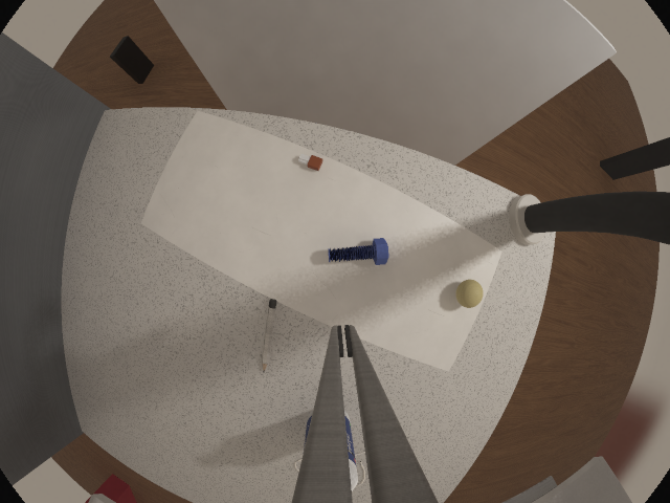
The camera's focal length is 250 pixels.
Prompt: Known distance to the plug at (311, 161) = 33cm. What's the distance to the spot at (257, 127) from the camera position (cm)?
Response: 34.1cm

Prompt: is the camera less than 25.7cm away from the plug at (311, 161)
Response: No

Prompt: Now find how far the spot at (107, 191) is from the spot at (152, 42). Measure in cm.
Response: 202cm

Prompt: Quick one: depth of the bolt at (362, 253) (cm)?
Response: 32cm

